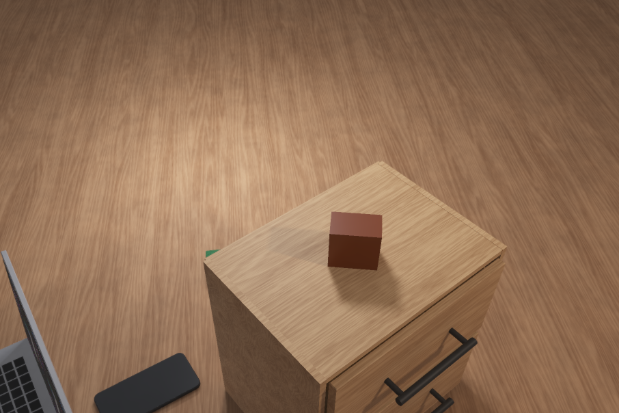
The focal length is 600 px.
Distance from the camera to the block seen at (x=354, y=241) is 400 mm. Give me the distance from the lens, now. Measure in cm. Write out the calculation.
Depth ≈ 40.0 cm (given)
So the depth is 40.0 cm.
